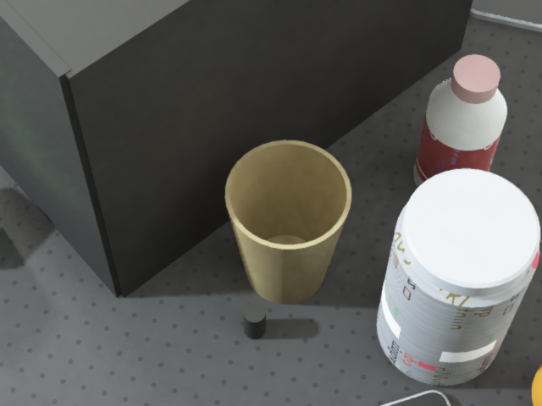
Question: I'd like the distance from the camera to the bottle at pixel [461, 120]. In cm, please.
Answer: 74.6 centimeters

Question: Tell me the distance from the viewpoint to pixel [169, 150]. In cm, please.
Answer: 69 centimeters

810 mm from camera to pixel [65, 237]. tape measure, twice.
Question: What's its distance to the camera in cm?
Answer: 81 centimeters

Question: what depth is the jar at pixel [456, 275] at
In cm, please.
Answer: 63.5 centimeters

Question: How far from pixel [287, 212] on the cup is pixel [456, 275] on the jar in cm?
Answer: 18.4 centimeters

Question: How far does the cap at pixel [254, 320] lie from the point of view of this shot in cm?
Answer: 75.3 centimeters

